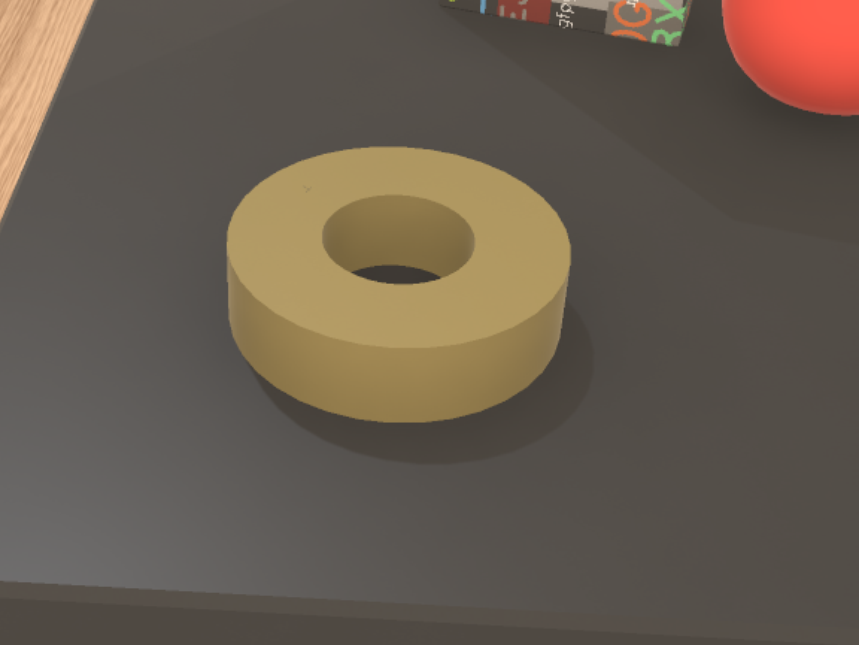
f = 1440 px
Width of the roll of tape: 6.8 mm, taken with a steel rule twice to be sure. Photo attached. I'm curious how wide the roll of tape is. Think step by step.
6.8 mm can't be right, so I'll go by the picture.
Distance from the camera ≈ 28.9 cm
Opposite edges: (228, 284), (565, 284)
Size in pixels = 565 - 228 = 337 px
True size = distance from the camera · size in pixels / focal length = 28.9 · 337 / 1440 = 6.8 cm
